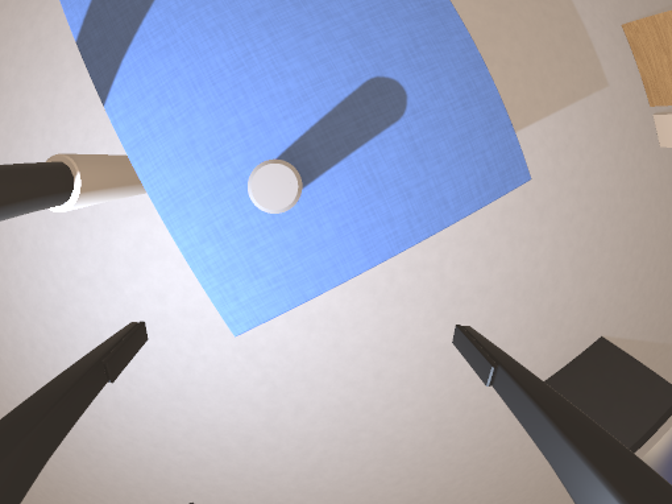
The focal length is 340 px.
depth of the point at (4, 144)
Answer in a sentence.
Its depth is about 1.03 m.

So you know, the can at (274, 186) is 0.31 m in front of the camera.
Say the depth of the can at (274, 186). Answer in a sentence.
You said it's 0.31 m.

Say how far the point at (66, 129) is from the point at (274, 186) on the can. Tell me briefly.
1.39 m

